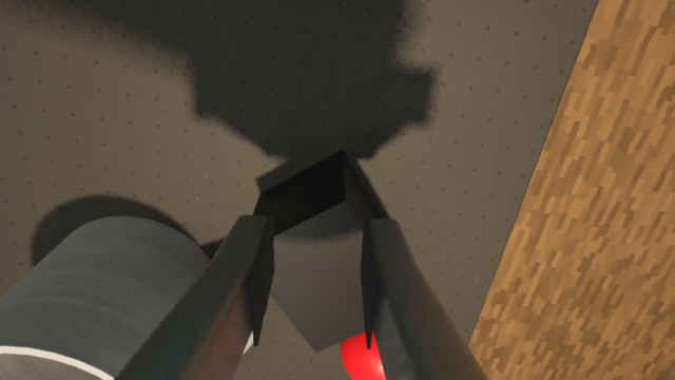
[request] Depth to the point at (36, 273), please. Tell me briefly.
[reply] Roughly 16.8 cm from the viewpoint.
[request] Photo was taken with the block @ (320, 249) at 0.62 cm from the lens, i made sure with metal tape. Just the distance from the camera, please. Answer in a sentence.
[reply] About 15.3 cm, going by the photo. Is 0.62 cm a typo?
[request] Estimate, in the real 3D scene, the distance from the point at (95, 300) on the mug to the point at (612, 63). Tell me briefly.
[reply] About 125.9 cm, straight-line.
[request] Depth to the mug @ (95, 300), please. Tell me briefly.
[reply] Roughly 15.4 cm from the viewpoint.
